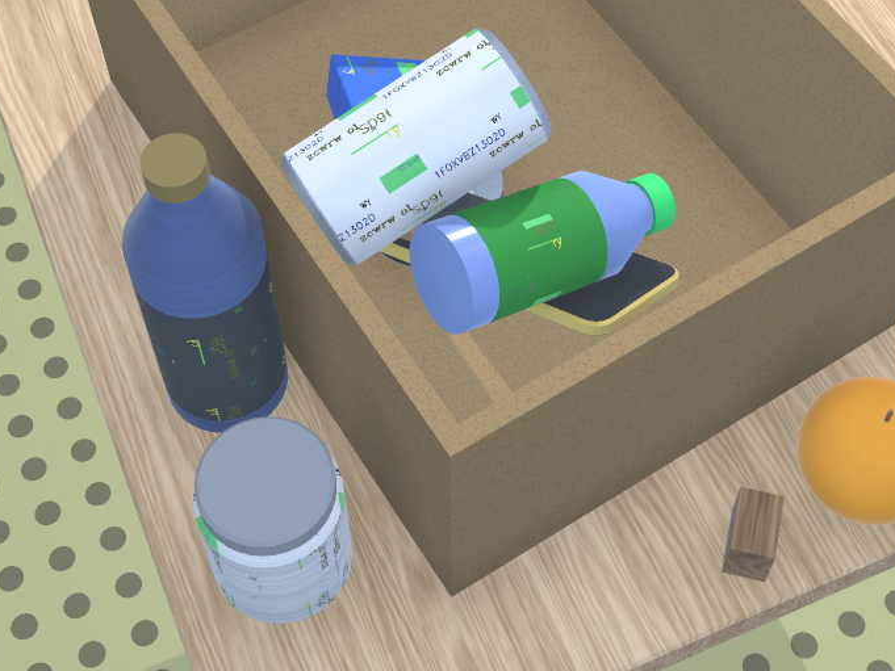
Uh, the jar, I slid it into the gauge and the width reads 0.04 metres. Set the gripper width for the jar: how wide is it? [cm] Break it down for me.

Actual span: about 4.0 cm (from the question)
Answer: 4.0 cm
